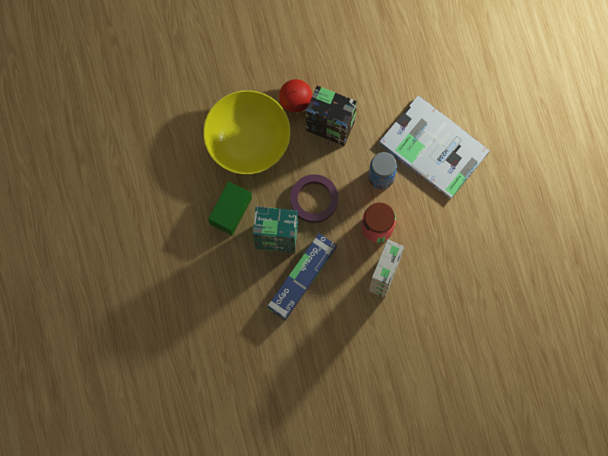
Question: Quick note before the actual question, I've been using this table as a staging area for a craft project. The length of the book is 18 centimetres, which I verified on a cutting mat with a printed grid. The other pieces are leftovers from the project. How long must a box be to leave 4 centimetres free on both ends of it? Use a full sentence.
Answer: That comes to 26 centimetres.

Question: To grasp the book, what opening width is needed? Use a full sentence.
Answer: The book has a width of 12 centimetres.

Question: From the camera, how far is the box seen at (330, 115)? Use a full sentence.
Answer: The distance from the camera to the box seen at (330, 115) is 279 centimetres.

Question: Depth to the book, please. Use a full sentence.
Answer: The z-distance from the camera to the book is 291 centimetres.

